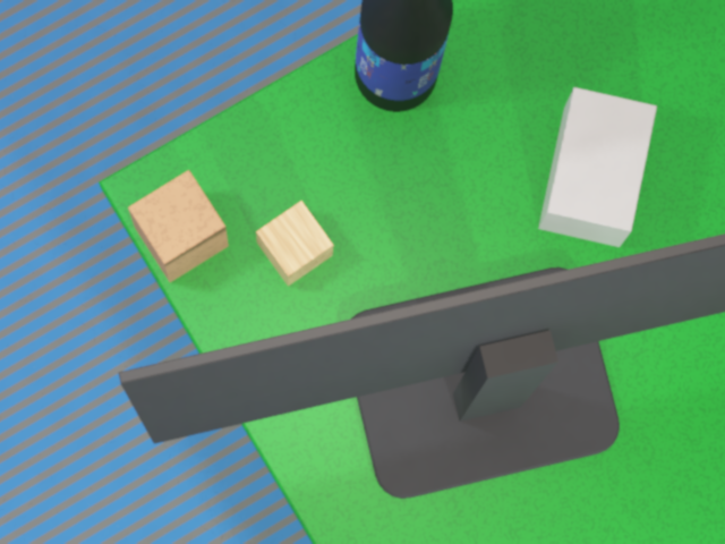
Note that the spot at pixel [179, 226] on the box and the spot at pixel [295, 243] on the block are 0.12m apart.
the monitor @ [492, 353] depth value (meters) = 1.84
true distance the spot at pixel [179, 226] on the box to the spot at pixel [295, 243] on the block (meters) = 0.12
